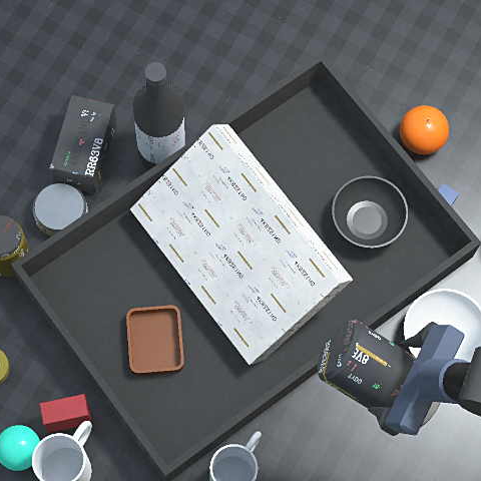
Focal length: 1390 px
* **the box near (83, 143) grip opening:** 8 cm
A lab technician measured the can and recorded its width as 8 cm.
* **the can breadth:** 8 cm
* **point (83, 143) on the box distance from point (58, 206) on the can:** 10 cm
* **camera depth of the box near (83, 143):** 204 cm
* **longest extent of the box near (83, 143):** 13 cm
